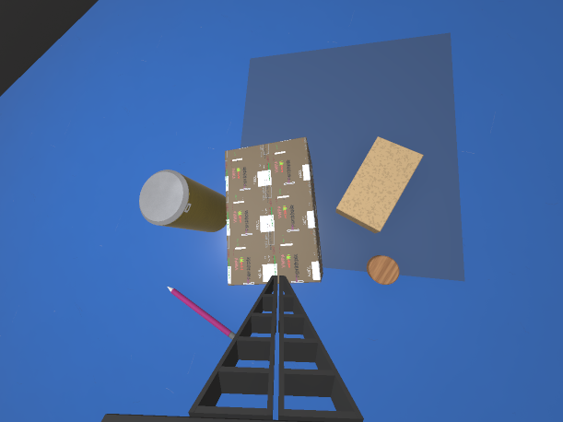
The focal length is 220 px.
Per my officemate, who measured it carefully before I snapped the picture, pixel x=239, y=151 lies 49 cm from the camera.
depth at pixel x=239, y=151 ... 49 cm.
